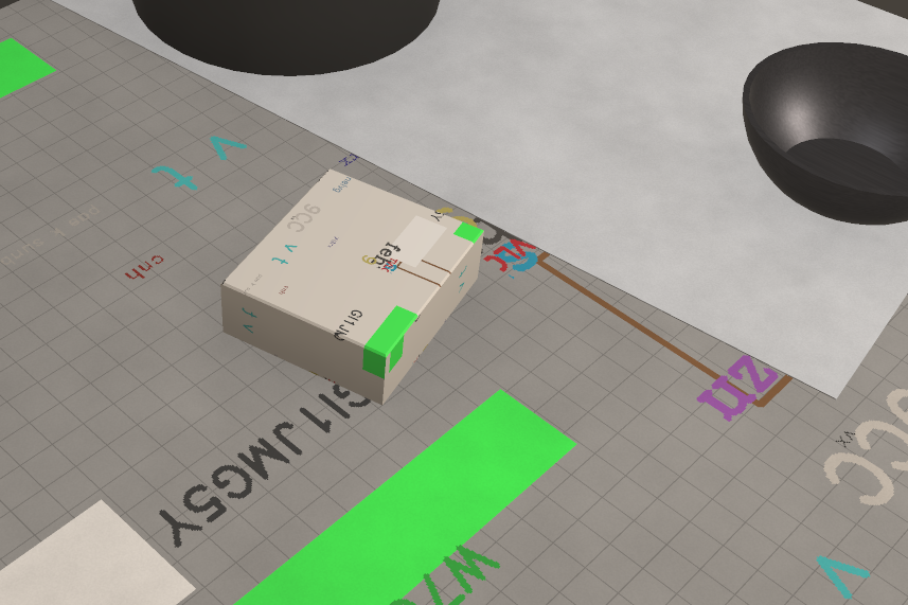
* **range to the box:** 20.2 inches
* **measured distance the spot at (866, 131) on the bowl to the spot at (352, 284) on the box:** 10.9 inches
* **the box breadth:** 3.1 inches
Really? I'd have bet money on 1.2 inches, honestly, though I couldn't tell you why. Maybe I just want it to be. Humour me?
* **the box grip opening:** 3.1 inches
